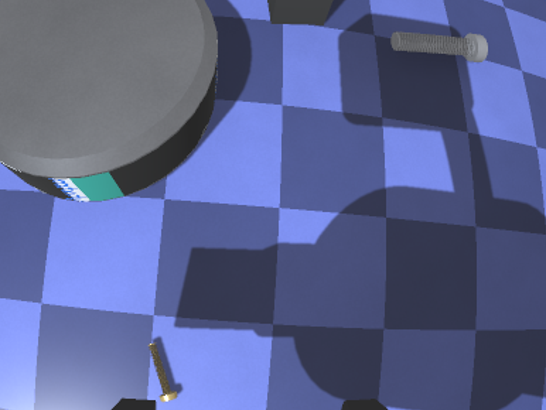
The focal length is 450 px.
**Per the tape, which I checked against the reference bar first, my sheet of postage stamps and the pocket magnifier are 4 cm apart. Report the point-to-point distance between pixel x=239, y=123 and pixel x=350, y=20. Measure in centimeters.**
7

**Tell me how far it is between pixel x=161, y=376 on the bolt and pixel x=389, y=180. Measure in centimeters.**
10.4

